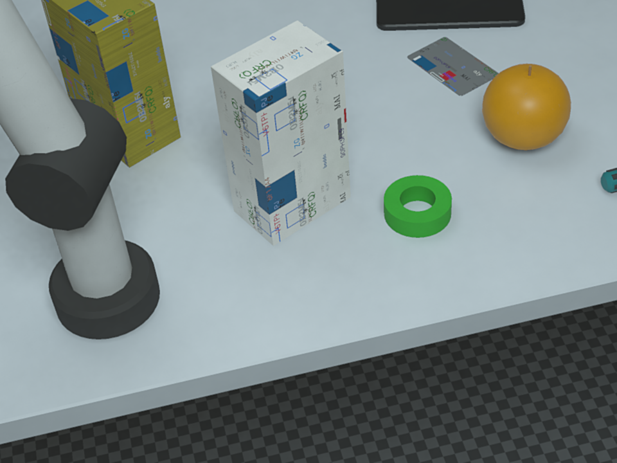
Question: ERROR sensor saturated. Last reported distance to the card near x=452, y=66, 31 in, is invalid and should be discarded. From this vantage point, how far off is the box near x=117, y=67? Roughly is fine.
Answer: Approx. 39 in.

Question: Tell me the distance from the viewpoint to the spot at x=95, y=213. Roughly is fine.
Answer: Approx. 33 in.

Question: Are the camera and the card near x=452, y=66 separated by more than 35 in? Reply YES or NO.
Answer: YES.

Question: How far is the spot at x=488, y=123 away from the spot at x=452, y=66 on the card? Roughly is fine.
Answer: Approx. 5 in.

